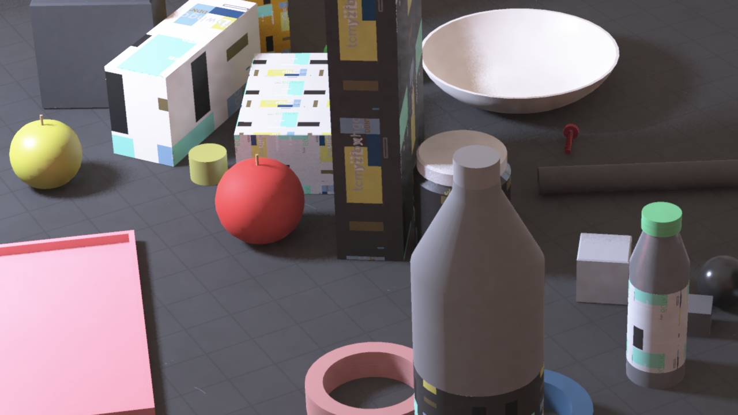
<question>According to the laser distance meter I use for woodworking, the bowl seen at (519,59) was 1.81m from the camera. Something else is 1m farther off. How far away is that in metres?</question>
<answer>2.81</answer>
